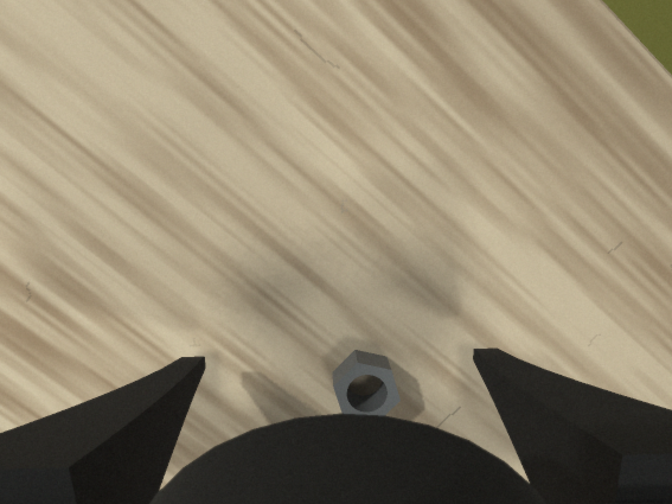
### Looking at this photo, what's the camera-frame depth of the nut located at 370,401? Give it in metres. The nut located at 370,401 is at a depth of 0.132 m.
0.132 metres.

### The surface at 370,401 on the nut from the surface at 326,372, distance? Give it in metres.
0.016 metres.

